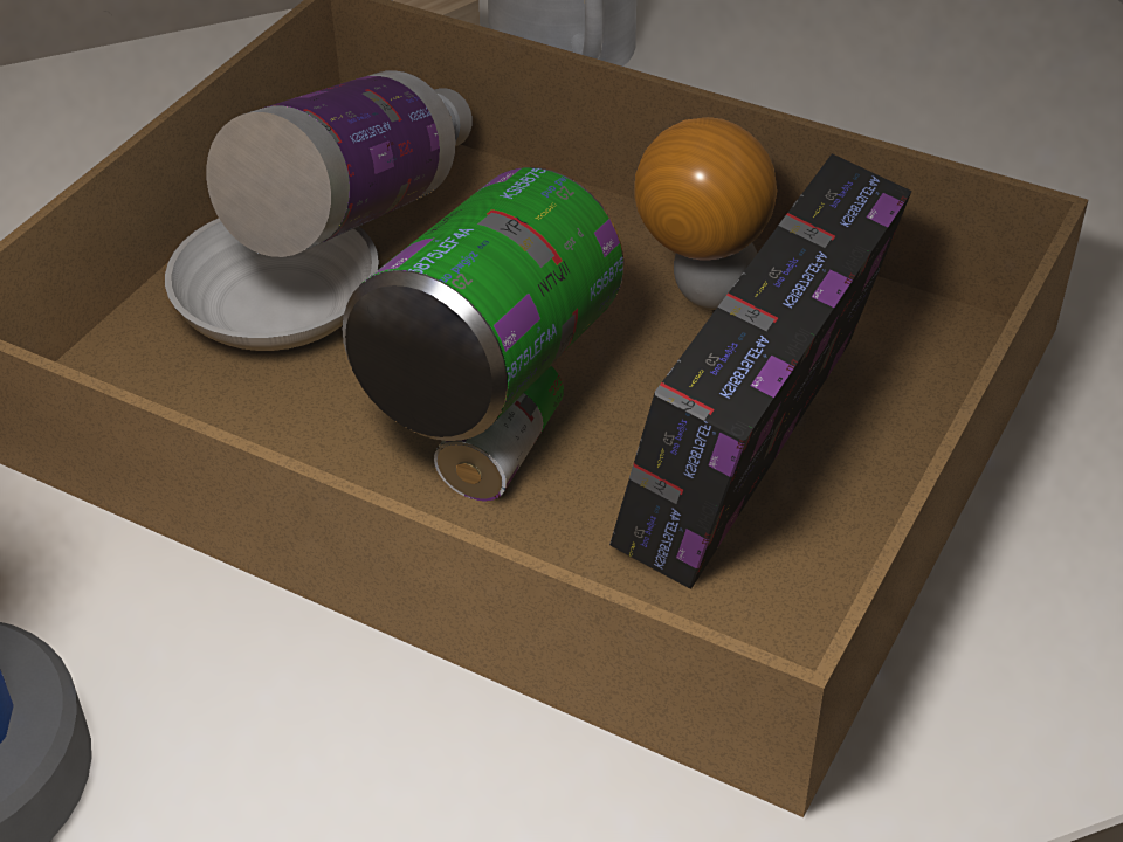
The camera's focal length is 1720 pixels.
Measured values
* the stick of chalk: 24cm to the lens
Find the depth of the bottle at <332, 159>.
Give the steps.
Actual size ~ 6.0 cm
Edges: (313, 92), (368, 220)
Size in pixels = sqrt((368 - 313)**2 + (220 - 92)**2) = 139 px
Distance from the camera = focal length * actual size / size in pixels = 1720 * 6.0 / 139 = 74.2 cm
